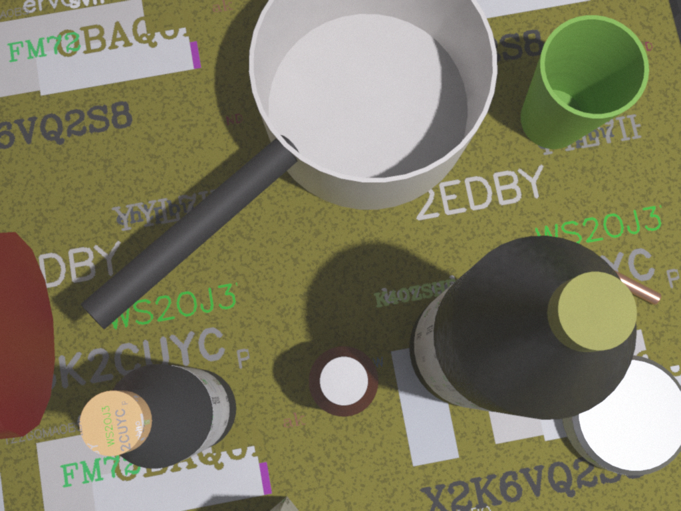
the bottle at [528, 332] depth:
337 mm.
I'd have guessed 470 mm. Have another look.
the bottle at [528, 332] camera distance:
337 mm.
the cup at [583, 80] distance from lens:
615 mm.
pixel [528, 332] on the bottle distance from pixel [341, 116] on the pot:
342 mm.
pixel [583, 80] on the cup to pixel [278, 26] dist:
235 mm.
